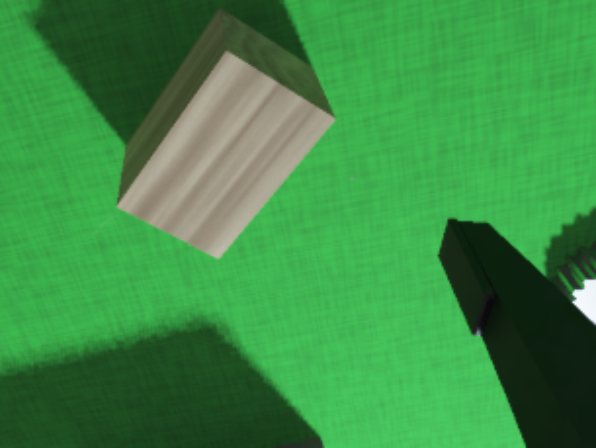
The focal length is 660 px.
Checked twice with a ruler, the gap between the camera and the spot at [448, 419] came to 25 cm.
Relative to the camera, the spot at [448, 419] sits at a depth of 25 cm.
